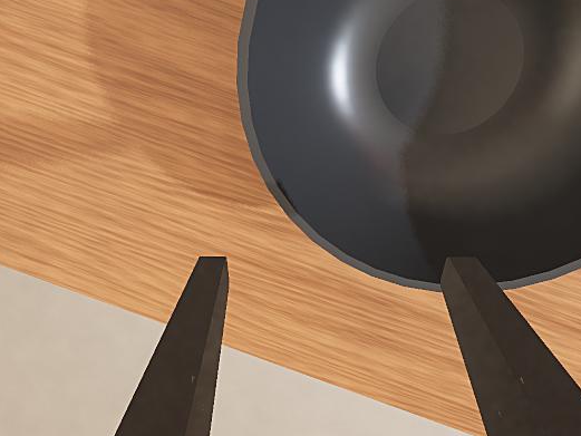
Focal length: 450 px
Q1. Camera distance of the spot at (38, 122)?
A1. Approx. 18.7 cm

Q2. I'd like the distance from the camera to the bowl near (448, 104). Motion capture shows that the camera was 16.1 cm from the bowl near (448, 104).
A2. 16.1 cm

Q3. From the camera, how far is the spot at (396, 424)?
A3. Approx. 123.6 cm

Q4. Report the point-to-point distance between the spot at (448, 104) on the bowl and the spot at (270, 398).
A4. Approx. 124.7 cm

